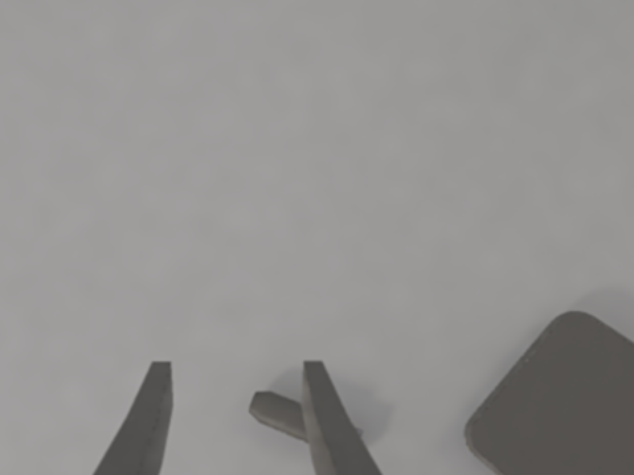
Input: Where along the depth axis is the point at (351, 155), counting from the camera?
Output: 25.3 cm
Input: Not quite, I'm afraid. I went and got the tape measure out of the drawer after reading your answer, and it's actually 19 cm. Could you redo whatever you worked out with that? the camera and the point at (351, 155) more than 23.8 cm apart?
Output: no
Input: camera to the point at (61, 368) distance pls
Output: 18 cm
